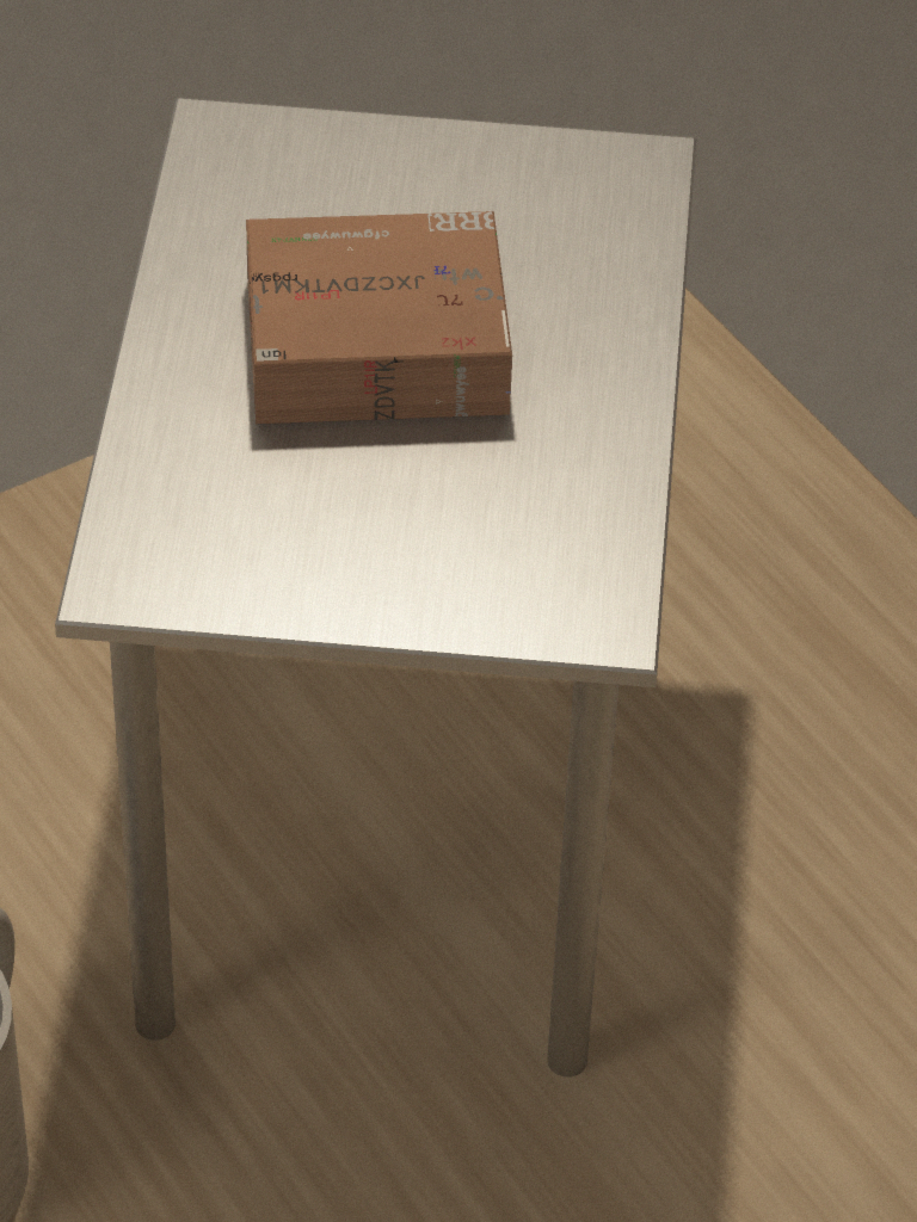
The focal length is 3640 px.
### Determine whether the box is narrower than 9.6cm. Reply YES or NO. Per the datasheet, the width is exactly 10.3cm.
NO

